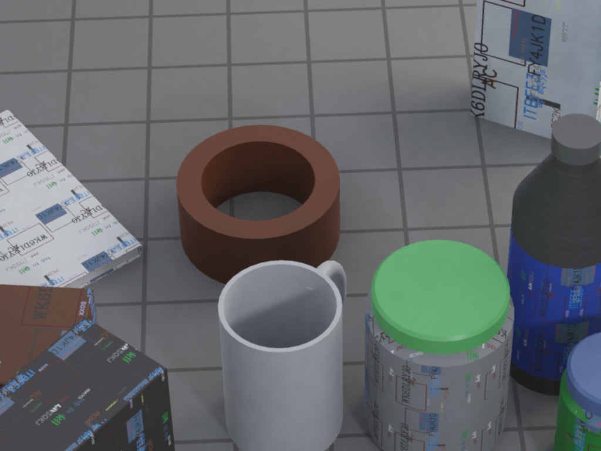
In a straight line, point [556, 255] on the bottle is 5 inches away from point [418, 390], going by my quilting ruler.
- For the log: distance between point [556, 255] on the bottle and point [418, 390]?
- 5 inches, going by the figure you gave.
